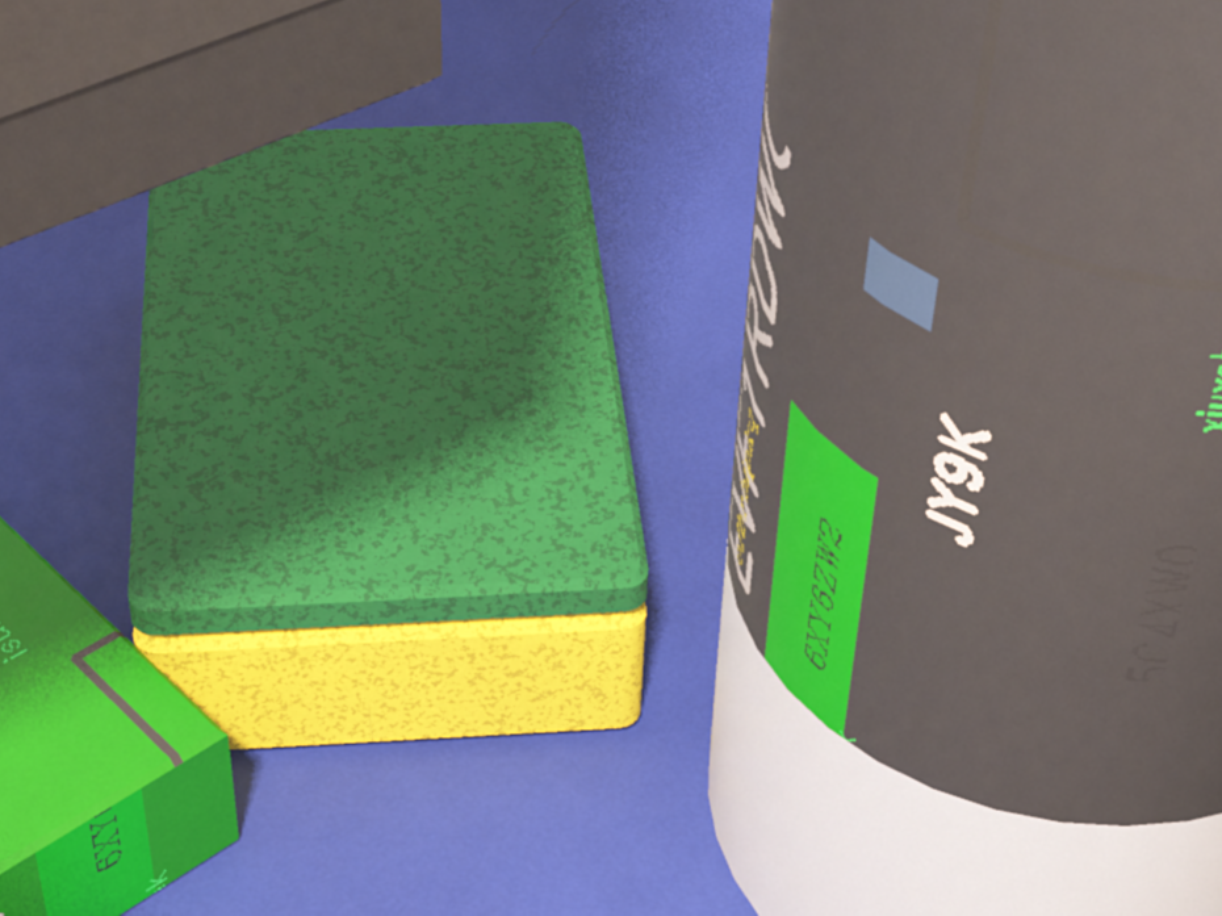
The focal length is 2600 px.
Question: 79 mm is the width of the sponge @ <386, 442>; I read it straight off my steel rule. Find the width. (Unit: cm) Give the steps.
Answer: True size = 7.9 cm (as stated)
There's nothing to calculate: the width is 7.9 cm.
